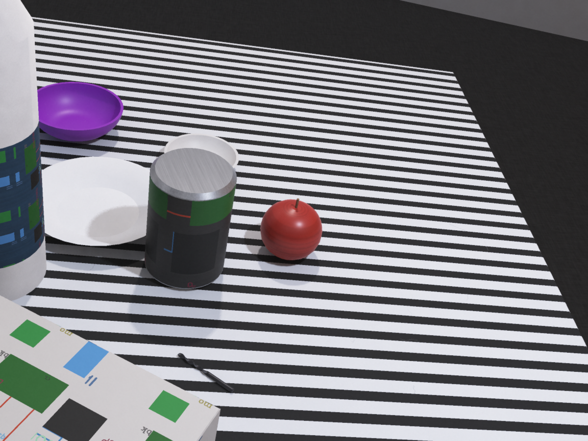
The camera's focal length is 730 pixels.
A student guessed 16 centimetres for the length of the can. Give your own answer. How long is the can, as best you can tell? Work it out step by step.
Distance ≈ 64.9 cm
Endpoints: (186, 288), (194, 148)
Size in the image = sqrt((194 - 186)^2 + (288 - 148)^2) = 140 px
Physical size = distance * size in the image / focal length = 64.9 * 140 / 730 = 12.4 cm
